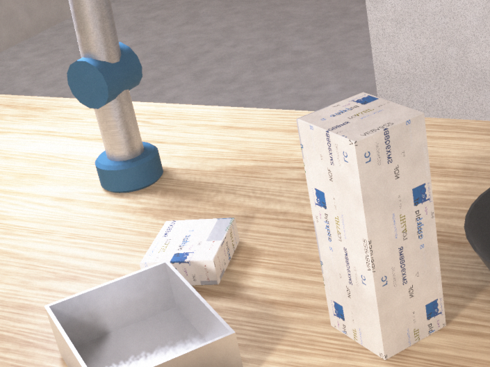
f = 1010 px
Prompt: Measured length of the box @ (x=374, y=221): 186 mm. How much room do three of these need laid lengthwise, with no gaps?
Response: 558 mm

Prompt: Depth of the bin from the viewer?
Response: 791 mm

